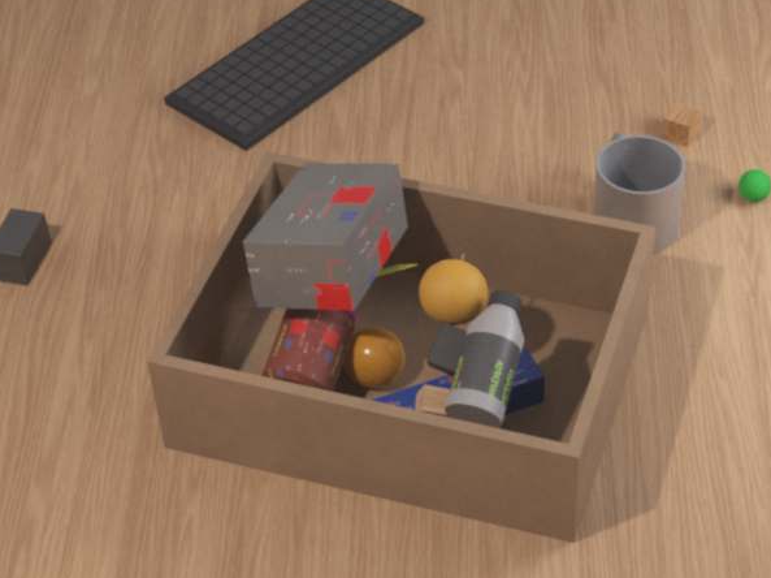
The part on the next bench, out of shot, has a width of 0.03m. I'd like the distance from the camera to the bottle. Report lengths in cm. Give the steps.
Physical size ≈ 5.1 cm
Edges: (461, 349), (516, 365)
Apparent size = √((516 - 461)² + (365 - 349)²) = 57 px
Focal length ≈ 1810 px
Depth = focal length × physical size / apparent size = 1810 × 5.1 / 57 = 161.9 cm
